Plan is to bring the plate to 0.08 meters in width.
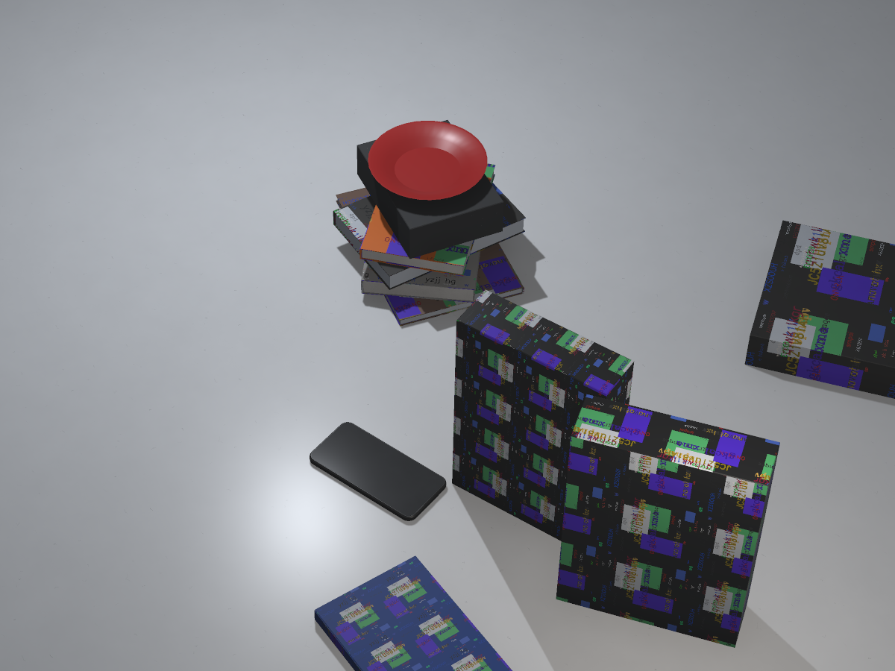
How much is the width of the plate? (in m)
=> 0.14
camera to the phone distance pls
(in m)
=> 2.28
